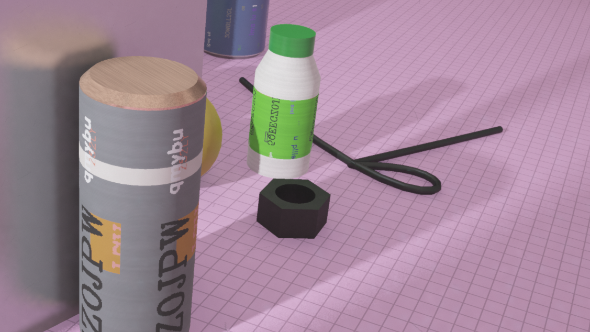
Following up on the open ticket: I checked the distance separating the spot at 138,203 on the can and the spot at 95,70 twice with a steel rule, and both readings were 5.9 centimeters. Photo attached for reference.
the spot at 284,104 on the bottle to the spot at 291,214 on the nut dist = 8.7 centimeters
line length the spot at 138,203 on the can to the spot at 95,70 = 5.9 centimeters
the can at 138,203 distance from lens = 35.5 centimeters
